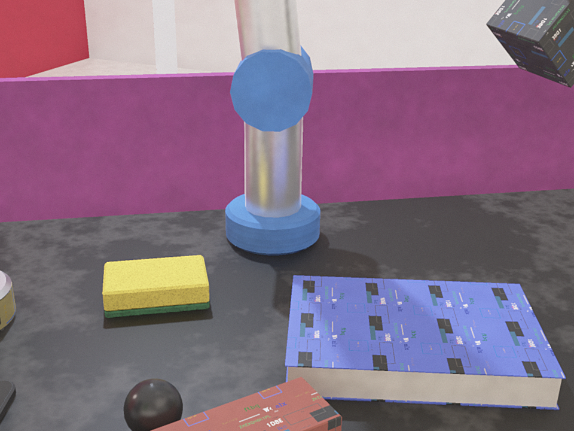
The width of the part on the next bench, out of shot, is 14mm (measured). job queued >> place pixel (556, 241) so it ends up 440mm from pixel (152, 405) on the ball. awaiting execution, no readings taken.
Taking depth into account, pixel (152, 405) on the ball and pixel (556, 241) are 504mm apart.
